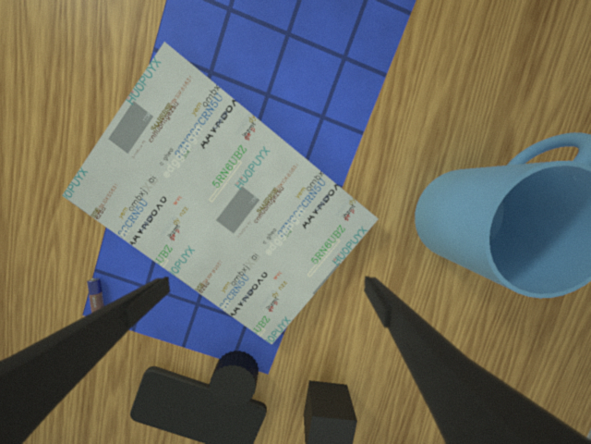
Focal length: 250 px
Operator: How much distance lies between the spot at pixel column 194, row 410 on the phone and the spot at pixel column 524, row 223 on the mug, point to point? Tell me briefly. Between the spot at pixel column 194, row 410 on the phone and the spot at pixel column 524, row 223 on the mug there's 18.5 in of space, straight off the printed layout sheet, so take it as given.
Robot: It comes to 18.5 in.
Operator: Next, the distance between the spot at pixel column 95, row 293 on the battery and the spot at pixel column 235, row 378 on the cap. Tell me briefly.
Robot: 7.9 in
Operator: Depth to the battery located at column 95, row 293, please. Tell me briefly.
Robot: It's 12 in away.
